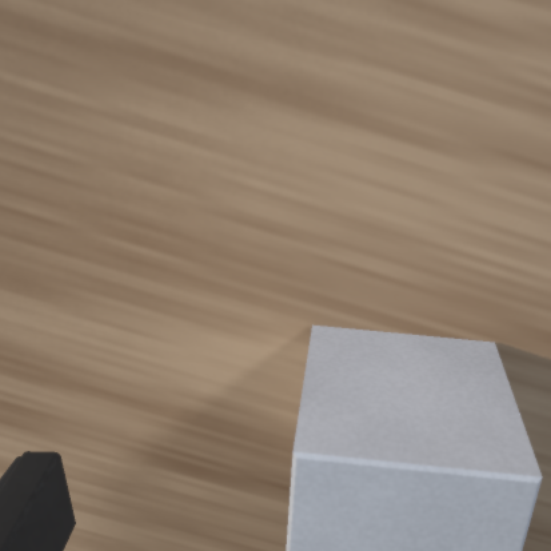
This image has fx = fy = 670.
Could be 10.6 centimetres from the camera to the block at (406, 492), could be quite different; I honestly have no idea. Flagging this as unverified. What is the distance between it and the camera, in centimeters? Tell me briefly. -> Maybe 8.8 centimetres.
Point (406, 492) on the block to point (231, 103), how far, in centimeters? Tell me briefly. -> Looks like 6.4 centimetres.
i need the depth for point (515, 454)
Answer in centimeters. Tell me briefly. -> Looks like 8.9 centimetres.
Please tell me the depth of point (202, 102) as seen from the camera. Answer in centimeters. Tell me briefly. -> Roughly 10.8 centimetres from the viewpoint.
